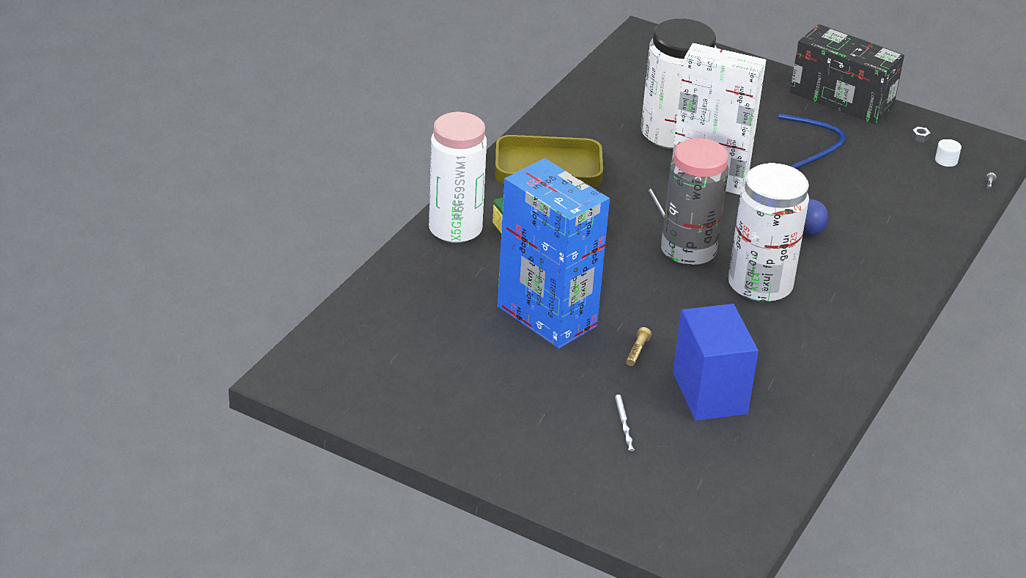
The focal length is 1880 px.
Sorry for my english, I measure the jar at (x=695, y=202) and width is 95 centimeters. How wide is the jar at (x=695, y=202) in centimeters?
95 centimeters can't be right. It looks like about 6 centimeters.
